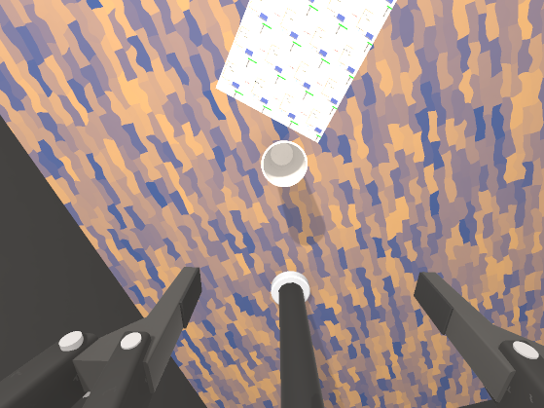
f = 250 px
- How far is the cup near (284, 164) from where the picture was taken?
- approx. 48.2 cm
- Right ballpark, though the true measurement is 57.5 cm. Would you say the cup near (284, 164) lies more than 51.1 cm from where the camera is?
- yep
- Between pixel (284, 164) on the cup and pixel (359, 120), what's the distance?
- approx. 19.1 cm
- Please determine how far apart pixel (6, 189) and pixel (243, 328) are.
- approx. 68.2 cm
